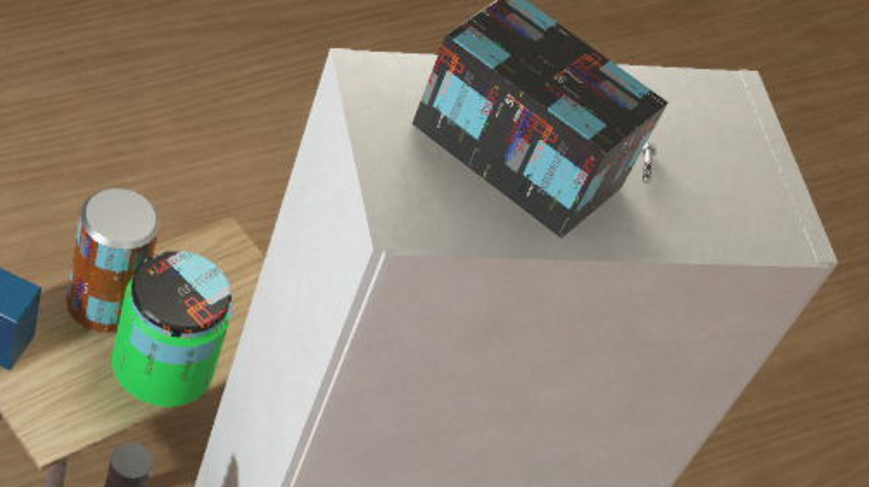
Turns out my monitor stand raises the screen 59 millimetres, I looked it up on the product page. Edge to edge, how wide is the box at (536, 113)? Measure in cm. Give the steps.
Distance from the camera ≈ 92.7 cm
Edge pixels: (442, 46), (626, 178)
Apparent size = √((626 - 442)² + (178 - 46)²) = 226 px
Focal length ≈ 1650 px
True size = distance from the camera × apparent size / focal length = 92.7 × 226 / 1650 = 12.7 cm
